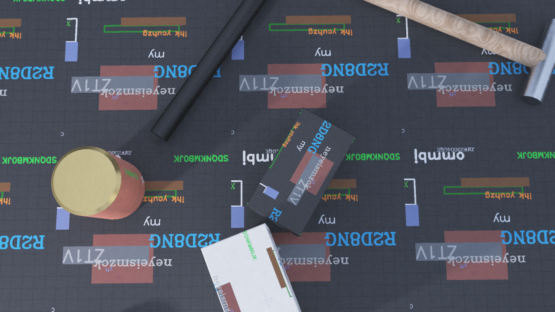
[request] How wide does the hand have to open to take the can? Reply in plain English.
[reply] The span of the can from edge to edge is 7.2 cm.
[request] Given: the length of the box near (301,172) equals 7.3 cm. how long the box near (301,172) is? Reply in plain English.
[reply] The true length of the box near (301,172), not its pixel size, is 7.3 cm.
